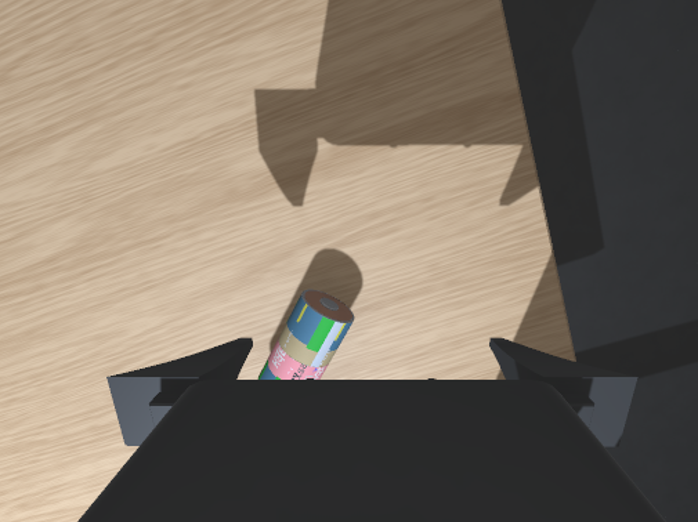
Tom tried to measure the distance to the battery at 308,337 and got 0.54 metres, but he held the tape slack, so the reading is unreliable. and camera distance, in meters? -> 0.18 metres
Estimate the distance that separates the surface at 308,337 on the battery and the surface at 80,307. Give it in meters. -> 0.15 metres
